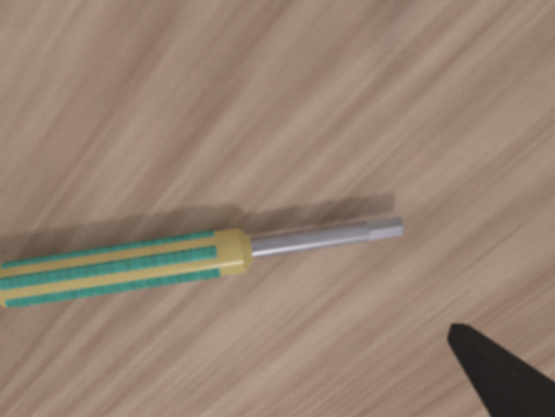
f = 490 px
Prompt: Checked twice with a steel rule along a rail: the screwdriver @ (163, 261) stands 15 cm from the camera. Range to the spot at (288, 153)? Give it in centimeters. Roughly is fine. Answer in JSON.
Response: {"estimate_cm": 16}

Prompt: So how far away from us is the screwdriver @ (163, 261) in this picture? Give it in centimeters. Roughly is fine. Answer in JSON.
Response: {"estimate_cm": 15}

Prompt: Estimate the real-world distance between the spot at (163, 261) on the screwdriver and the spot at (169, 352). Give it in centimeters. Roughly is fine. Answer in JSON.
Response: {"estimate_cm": 5}

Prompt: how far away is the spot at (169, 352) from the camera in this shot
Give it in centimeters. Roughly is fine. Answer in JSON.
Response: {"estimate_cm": 19}

